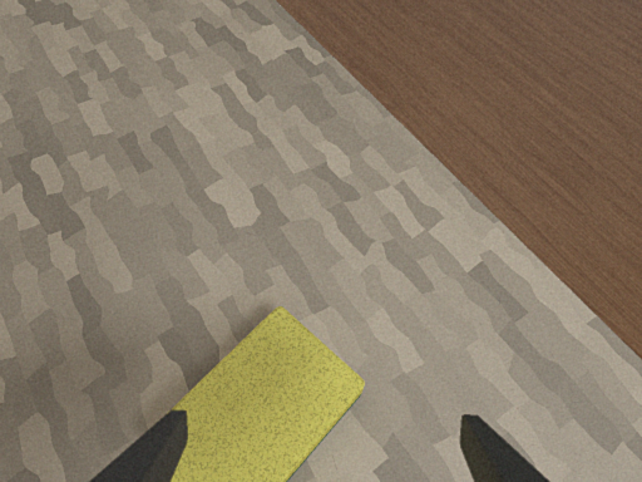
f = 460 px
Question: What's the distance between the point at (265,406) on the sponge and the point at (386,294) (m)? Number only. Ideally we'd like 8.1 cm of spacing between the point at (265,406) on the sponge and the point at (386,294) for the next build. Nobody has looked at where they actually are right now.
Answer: 0.11

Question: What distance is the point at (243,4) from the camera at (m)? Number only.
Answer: 0.468

